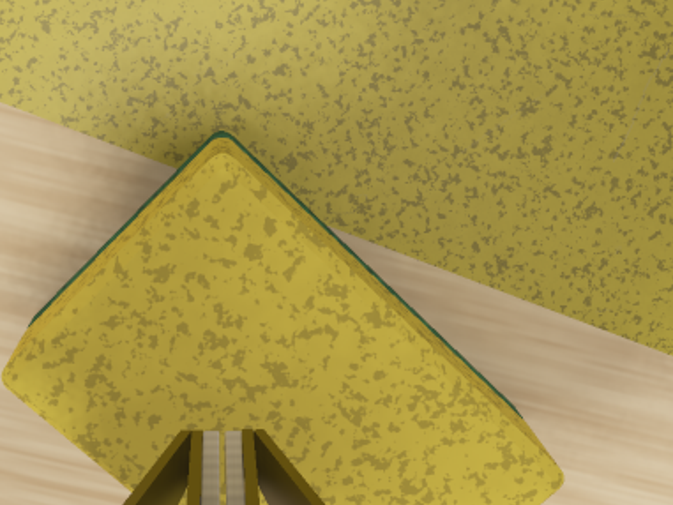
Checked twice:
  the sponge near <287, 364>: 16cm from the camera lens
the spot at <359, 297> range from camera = 16cm
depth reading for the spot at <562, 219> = 19cm
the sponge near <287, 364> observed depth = 16cm
